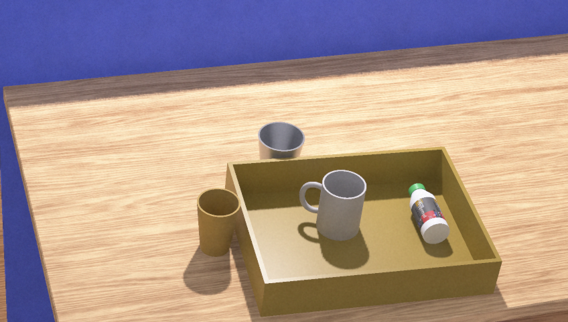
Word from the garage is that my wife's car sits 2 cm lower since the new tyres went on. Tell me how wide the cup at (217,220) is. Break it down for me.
Depth ≈ 220.0 cm
Opposite edges: (198, 222), (236, 222)
Size in the image = 236 - 198 = 38 px
Focal length ≈ 1340 px
Actual size = depth * size in the image / focal length = 220.0 * 38 / 1340 = 6.2 cm
